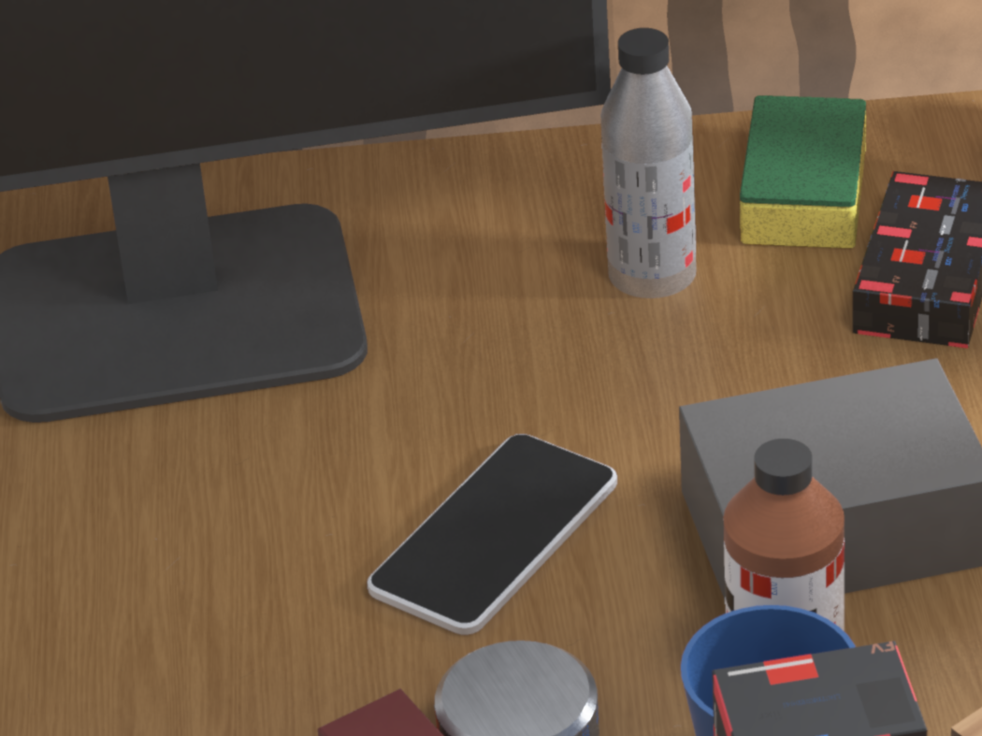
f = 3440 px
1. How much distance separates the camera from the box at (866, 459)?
~1.88 m
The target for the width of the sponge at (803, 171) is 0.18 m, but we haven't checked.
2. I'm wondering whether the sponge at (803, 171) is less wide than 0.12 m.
yes
